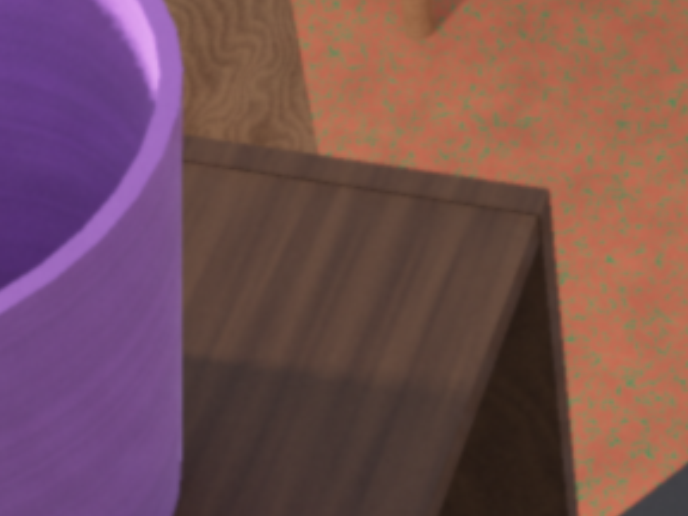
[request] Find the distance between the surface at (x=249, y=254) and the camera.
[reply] 389 millimeters
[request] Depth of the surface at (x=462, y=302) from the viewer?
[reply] 377 millimeters
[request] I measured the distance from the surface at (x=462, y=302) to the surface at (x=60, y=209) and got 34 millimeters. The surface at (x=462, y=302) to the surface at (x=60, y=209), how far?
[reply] 34 millimeters
